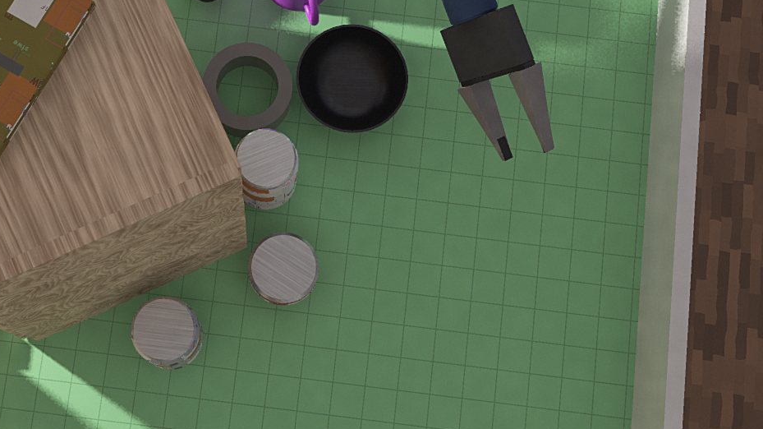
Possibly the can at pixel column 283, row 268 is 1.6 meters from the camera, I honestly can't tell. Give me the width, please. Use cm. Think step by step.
Distance from the camera ≈ 165.7 cm
Opposite edges: (248, 269), (319, 269)
Span in pixels = 319 − 248 = 71 px
Focal length ≈ 1390 px
Actual span = distance from the camera × span in pixels / focal length = 165.7 × 71 / 1390 = 8.5 cm
